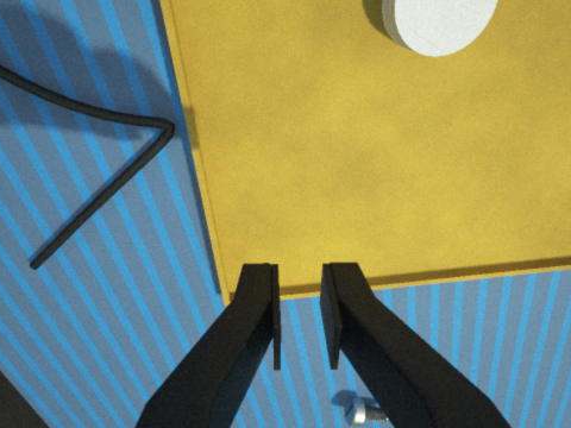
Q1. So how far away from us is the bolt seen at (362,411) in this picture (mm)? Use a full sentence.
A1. The distance between the lens and the bolt seen at (362,411) is 314 mm.

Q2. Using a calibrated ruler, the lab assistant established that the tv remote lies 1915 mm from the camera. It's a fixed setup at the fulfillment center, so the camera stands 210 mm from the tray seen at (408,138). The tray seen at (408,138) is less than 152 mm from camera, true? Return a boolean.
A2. False

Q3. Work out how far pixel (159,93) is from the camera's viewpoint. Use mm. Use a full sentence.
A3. The camera sees pixel (159,93) at a depth of 189 mm.

